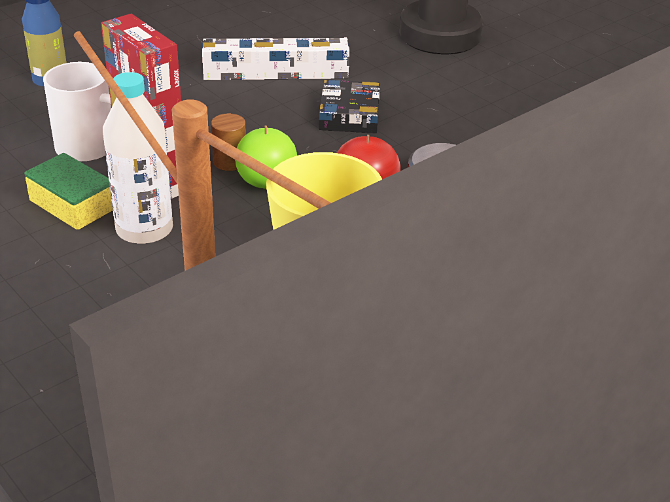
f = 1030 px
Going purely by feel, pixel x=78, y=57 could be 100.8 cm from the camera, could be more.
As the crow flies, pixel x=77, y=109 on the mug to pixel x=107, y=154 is 16.2 cm.
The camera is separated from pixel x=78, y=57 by 144.2 cm.
